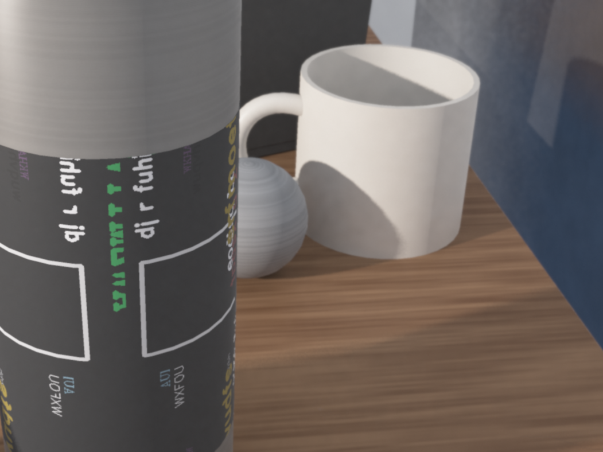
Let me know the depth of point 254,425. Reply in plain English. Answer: The distance between the lens and point 254,425 is 397mm.
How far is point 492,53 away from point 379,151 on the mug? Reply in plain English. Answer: Straight-line distance, point 379,151 on the mug to point 492,53: 357mm.
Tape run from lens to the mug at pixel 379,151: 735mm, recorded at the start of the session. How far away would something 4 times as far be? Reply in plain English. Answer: That comes to 2940mm.
